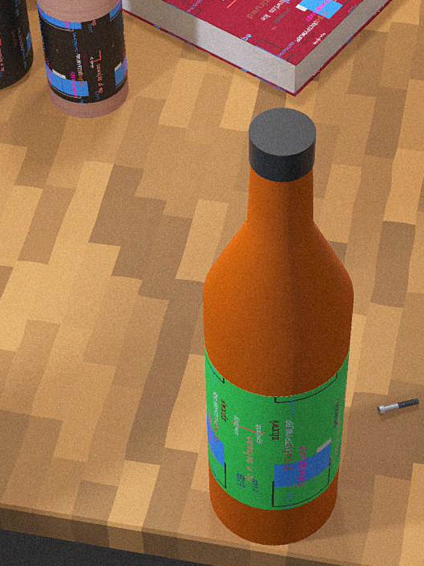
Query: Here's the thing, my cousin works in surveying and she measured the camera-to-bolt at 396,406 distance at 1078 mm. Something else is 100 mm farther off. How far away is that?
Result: 1178 mm
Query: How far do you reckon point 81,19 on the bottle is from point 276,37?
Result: 178 mm
